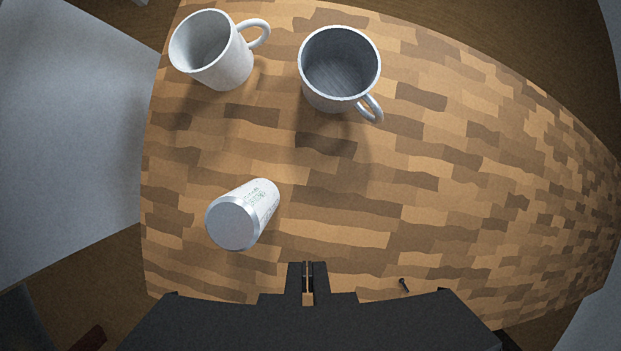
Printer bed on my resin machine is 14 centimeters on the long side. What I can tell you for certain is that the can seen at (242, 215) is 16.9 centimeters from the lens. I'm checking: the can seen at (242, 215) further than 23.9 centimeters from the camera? no
